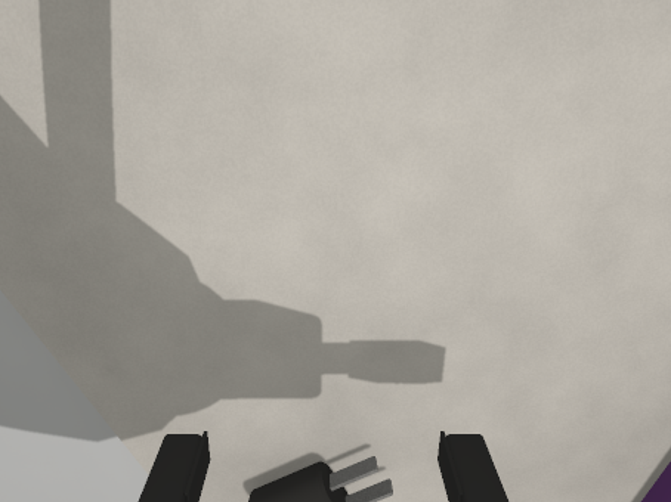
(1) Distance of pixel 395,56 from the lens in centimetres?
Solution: Roughly 13.7 centimeters
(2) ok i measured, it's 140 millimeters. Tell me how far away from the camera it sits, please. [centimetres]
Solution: 14 centimeters
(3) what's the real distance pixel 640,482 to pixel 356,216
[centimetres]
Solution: Roughly 16.2 centimeters
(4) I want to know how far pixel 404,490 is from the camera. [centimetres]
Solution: Roughly 20.3 centimeters
